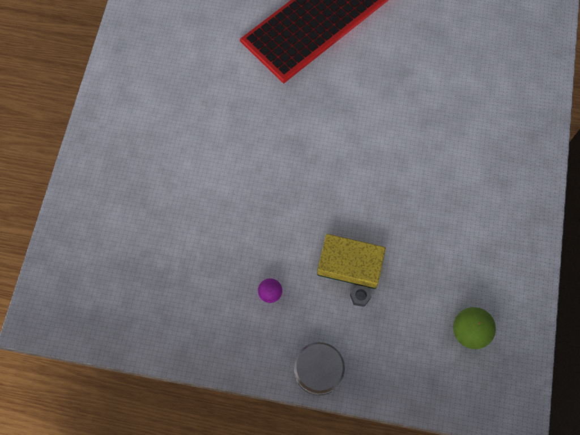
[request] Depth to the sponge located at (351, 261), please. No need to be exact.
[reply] 1.4 metres
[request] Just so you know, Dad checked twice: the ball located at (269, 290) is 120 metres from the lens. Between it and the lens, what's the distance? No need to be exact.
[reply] 120 metres can't be right. It looks like about 1.3 metres.
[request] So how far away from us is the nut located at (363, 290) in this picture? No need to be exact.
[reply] 1.4 metres
